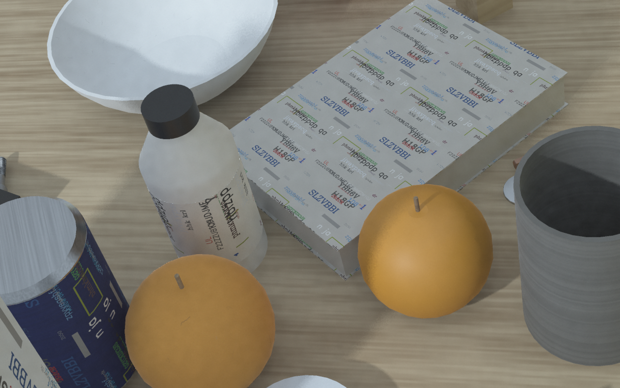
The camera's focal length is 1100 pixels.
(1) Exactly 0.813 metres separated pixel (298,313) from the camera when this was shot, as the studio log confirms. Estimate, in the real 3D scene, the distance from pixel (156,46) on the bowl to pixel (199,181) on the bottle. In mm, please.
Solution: 323 millimeters
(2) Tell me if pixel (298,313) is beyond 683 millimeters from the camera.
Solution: yes
